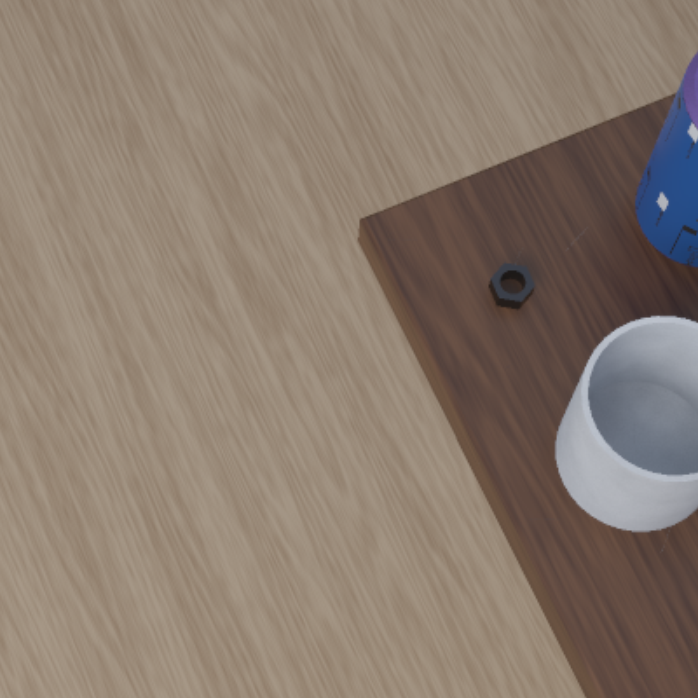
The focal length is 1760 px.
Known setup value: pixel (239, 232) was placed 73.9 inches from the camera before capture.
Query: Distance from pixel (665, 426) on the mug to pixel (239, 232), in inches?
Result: I get 42.2 inches.
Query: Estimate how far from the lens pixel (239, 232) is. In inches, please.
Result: 73.9 inches from the camera.
